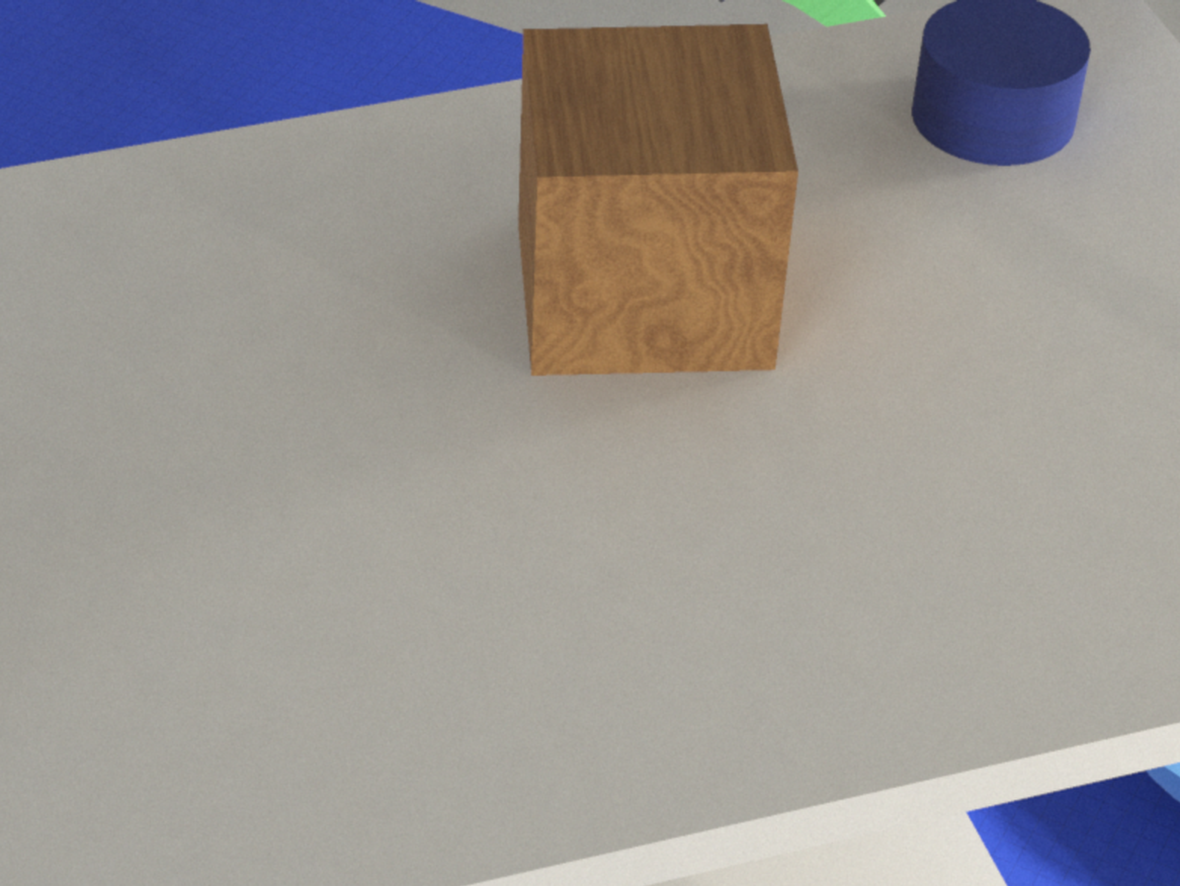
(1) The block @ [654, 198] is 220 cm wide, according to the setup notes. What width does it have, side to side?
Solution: That 220 cm doesn't fit this picture. I'd estimate 5.7 cm.
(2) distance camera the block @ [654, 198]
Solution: 55 cm
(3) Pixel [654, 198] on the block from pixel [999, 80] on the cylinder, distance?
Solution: 11.7 cm
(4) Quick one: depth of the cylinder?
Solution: 62.1 cm
